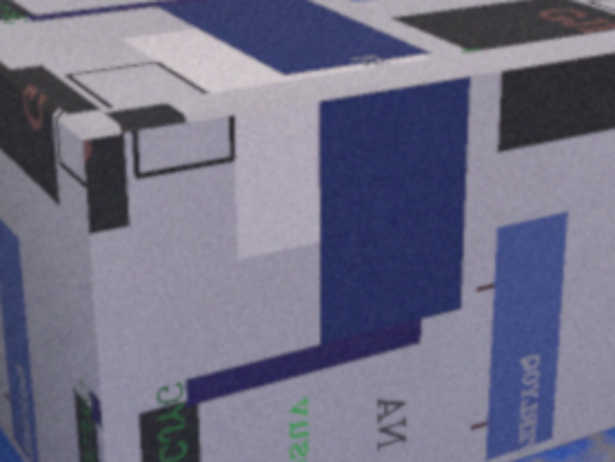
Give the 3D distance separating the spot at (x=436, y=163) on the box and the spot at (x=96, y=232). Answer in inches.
1.8
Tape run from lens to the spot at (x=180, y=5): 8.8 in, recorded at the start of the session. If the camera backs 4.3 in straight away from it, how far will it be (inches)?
13.1
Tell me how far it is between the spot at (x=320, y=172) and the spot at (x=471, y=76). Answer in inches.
1
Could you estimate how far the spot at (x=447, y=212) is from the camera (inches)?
7.7
